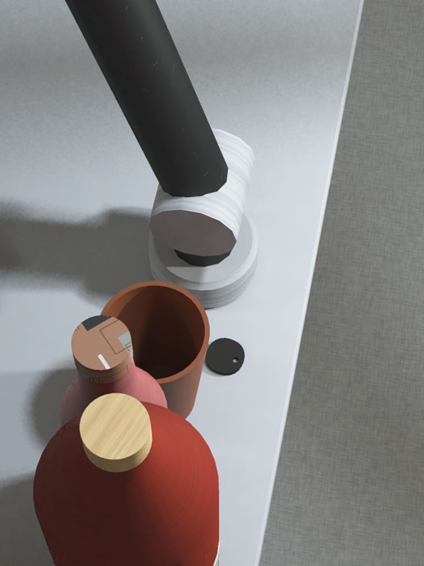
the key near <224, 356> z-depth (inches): 37.7
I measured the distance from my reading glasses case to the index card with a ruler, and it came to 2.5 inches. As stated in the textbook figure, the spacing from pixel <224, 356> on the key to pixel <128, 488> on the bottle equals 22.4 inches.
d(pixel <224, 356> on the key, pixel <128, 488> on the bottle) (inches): 22.4
